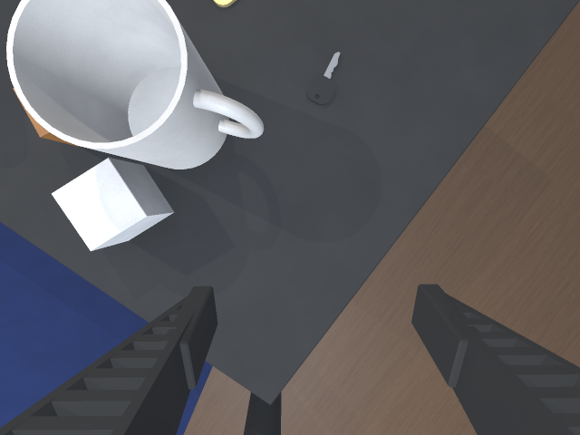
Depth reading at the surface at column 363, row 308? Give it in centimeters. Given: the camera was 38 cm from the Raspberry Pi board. 114.2 cm
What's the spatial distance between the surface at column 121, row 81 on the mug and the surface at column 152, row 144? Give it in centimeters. 10.6 cm
